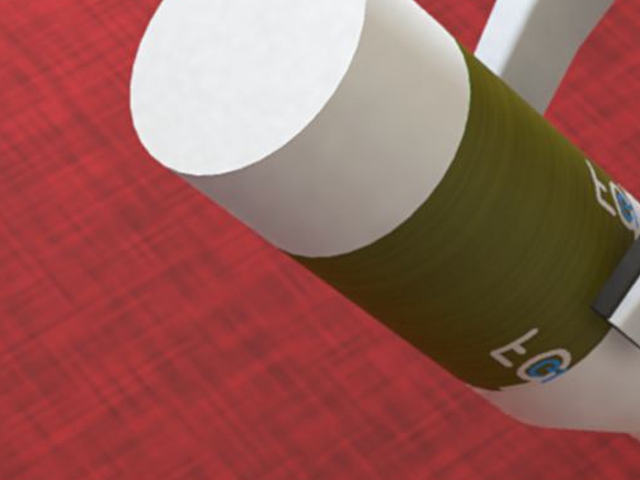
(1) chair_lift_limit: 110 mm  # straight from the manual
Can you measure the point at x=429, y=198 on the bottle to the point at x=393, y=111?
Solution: 25 mm
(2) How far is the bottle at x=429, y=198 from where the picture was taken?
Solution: 561 mm
